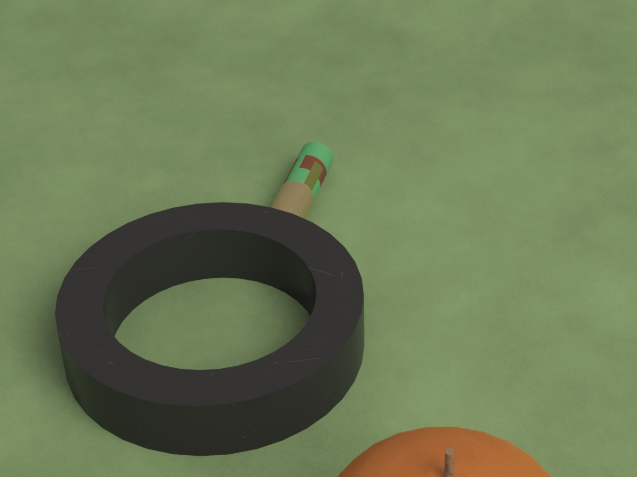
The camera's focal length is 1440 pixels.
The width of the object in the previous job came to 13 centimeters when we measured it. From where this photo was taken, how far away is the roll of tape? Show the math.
Real size ≈ 10.6 cm
Edges: (62, 353), (363, 304)
Size in pixels = √((363 - 62)² + (353 - 304)²) = 305 px
Distance = focal length × real size / size in pixels = 1440 × 10.6 / 305 = 50.0 cm
